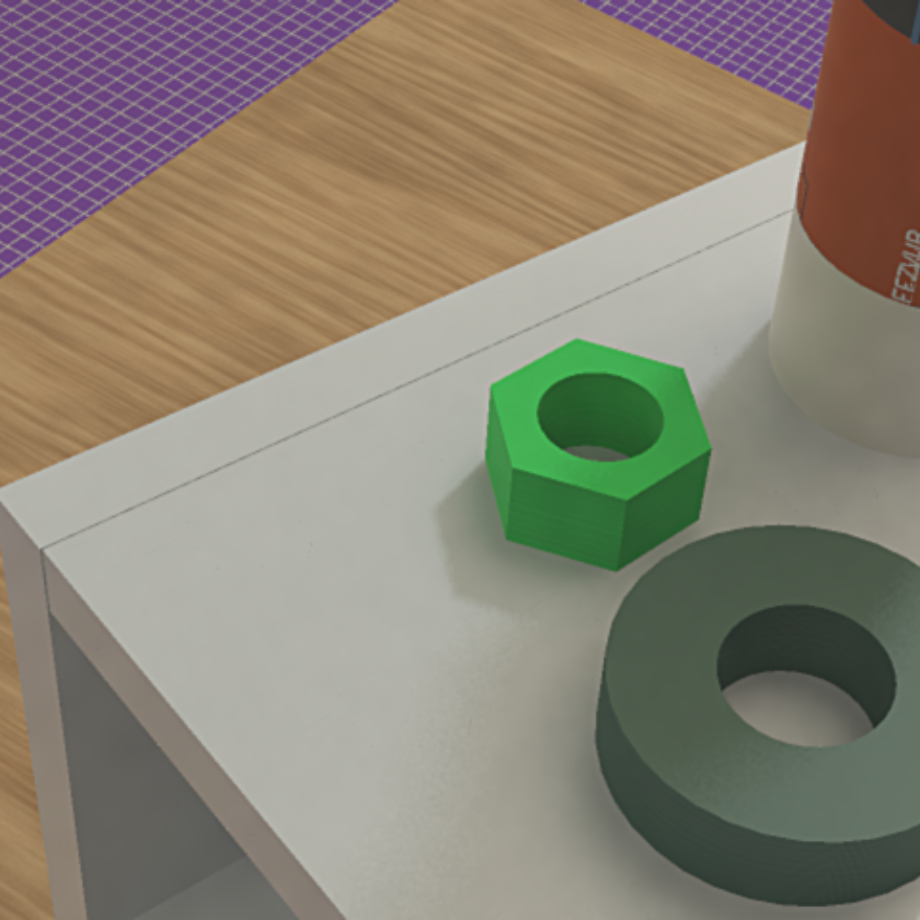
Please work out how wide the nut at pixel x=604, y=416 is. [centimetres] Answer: 4.3
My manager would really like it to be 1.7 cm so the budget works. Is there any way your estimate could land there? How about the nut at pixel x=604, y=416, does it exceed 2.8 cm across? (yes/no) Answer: Yes.
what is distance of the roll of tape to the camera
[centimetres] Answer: 37.4
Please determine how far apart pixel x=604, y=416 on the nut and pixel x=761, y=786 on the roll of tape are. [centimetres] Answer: 10
